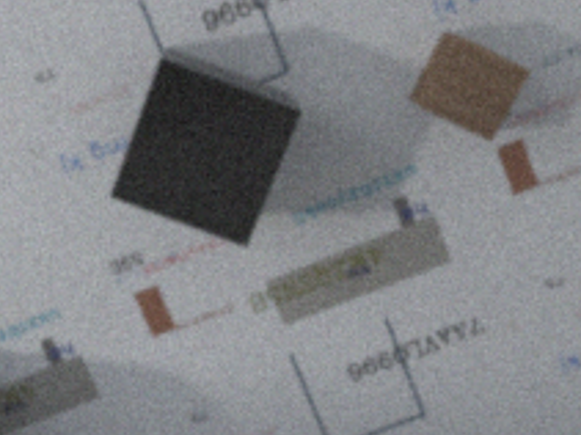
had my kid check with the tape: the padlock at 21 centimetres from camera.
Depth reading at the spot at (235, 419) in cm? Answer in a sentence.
The camera is separated from the spot at (235, 419) by 44 centimetres.
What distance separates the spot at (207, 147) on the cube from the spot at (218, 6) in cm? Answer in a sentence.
The vector from the spot at (207, 147) on the cube to the spot at (218, 6) has a length of 7.1 centimetres.
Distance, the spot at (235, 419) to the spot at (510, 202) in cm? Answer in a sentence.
Measured point to point, the spot at (235, 419) and the spot at (510, 202) are 14.9 centimetres apart.
